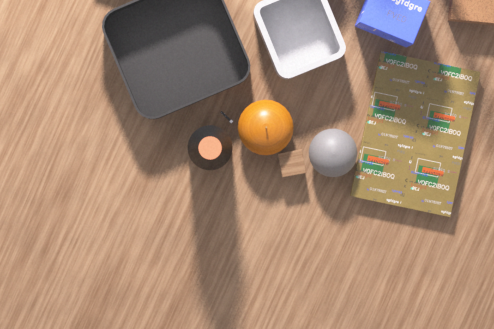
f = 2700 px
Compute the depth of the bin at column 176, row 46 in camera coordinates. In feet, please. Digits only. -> 12.2
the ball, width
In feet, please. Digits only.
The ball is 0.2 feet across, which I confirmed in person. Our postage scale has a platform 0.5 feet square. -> 0.2
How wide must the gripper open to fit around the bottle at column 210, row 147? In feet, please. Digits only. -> 0.2
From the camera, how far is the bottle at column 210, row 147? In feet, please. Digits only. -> 10.7
